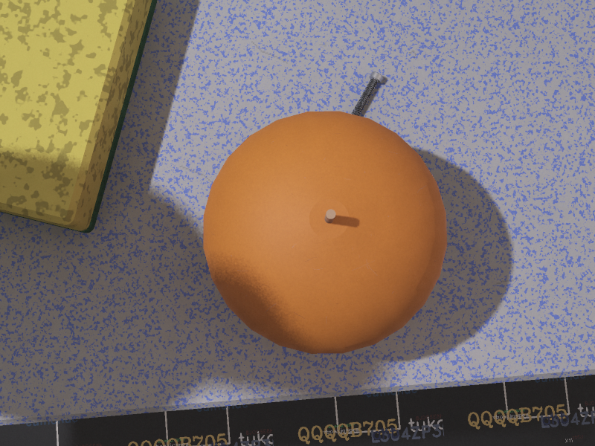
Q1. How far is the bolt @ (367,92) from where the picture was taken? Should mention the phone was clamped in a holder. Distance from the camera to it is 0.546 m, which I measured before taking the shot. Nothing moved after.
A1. From what you told me, 0.546 m.

